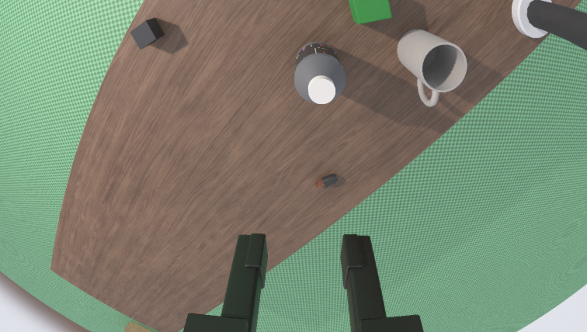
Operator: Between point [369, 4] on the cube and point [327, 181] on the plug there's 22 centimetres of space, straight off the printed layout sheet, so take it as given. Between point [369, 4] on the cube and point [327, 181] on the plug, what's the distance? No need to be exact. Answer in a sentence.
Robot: The vector from point [369, 4] on the cube to point [327, 181] on the plug has a length of 22 centimetres.
